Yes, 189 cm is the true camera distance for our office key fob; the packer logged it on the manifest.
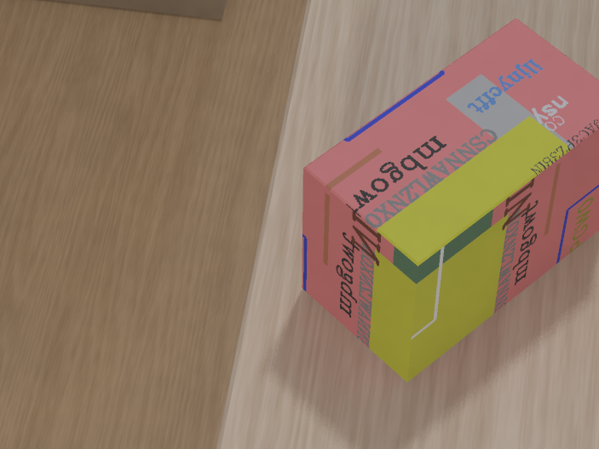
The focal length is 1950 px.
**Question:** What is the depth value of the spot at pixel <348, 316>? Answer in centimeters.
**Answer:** 78.8cm.

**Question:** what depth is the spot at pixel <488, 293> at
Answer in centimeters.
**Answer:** 78.3cm.

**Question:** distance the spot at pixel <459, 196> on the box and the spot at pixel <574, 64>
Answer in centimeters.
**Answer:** 8.4cm.

